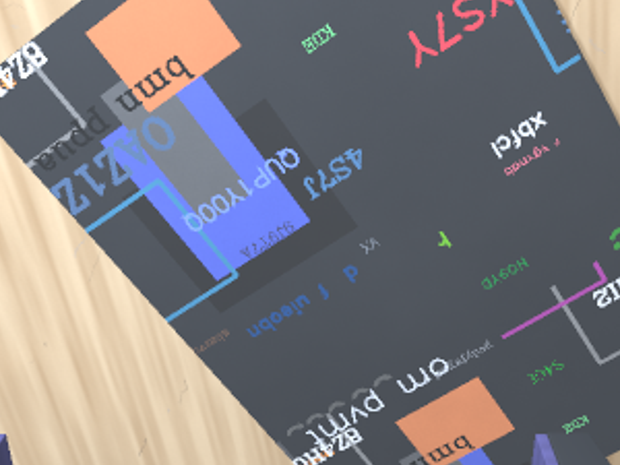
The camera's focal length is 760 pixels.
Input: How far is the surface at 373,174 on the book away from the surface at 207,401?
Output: Approximately 108 mm
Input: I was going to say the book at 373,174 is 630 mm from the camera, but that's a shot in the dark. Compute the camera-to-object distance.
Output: Approximately 213 mm
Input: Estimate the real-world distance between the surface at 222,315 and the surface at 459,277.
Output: Approximately 73 mm
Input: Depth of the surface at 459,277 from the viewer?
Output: Approximately 224 mm
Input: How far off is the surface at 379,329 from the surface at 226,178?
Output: Approximately 65 mm
